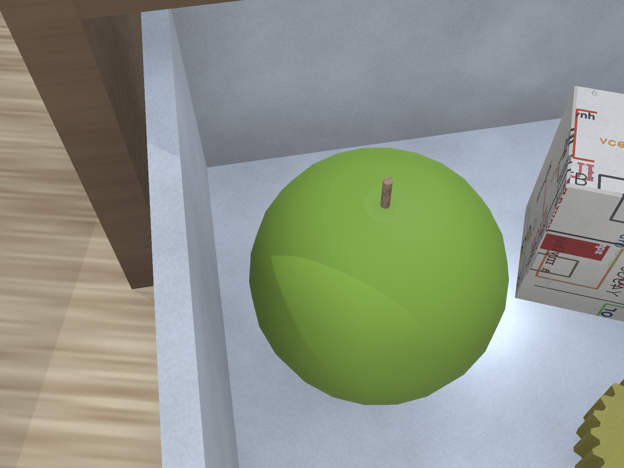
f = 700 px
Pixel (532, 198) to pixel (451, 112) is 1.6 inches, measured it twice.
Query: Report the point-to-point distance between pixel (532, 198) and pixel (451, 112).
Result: 1.6 inches.
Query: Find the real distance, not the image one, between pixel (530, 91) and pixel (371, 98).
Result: 2.1 inches.
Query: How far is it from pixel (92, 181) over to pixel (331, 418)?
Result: 3.3 inches.
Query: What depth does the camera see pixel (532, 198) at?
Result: 8 inches.
